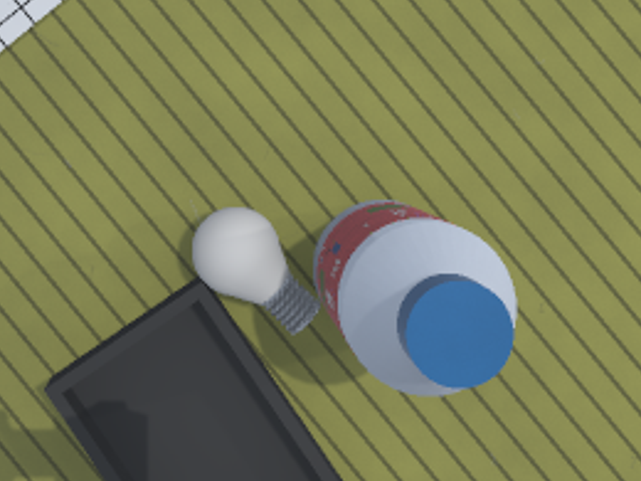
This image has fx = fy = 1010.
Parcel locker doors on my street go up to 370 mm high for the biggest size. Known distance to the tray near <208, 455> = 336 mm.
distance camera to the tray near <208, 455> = 336 mm.
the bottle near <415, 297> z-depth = 241 mm.
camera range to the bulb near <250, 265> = 306 mm.
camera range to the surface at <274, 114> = 327 mm.
